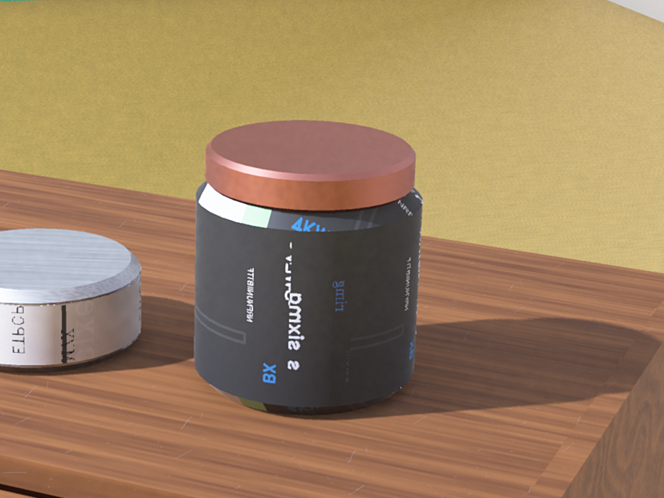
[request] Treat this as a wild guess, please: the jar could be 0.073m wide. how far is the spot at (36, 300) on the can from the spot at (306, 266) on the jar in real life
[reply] About 0.115m
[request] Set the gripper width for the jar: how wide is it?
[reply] About 0.086m
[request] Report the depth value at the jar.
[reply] About 0.676m
